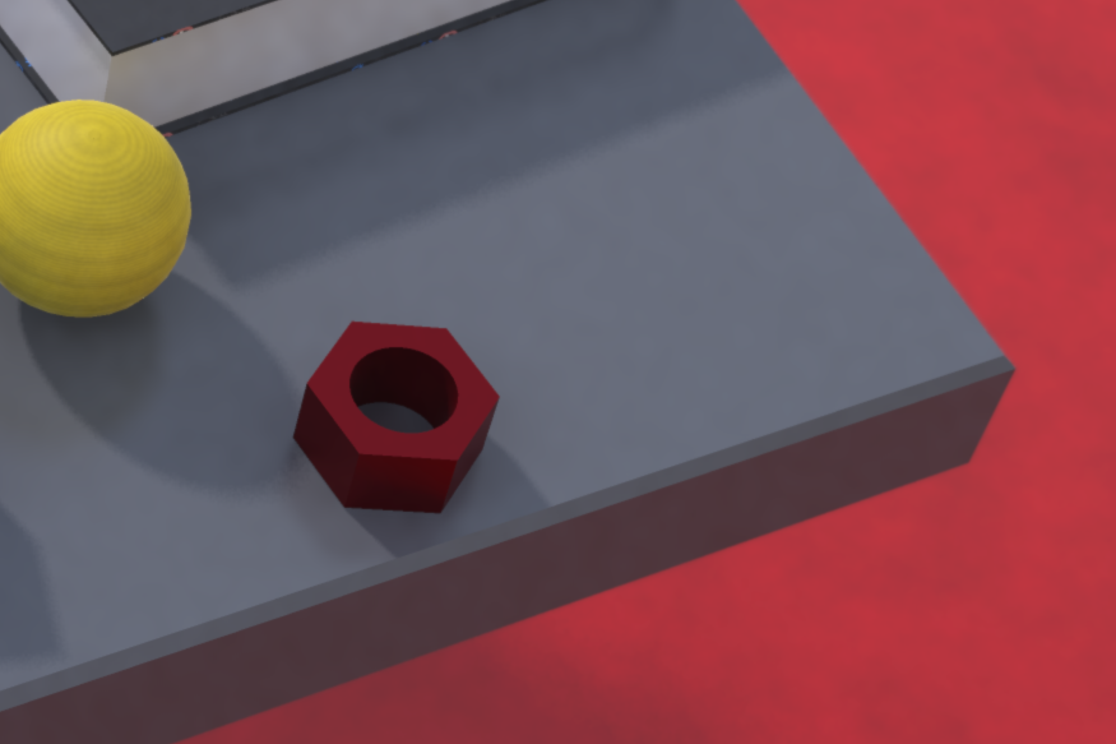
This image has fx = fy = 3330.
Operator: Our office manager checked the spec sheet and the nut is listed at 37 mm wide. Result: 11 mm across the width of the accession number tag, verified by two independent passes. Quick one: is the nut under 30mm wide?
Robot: No
